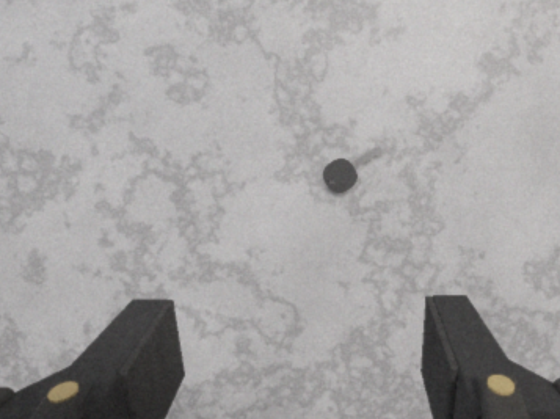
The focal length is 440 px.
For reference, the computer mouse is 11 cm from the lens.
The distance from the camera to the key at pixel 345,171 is 28.9 cm.
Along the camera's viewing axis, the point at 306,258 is 30.2 cm out.
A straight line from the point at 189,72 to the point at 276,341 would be 18.9 cm long.
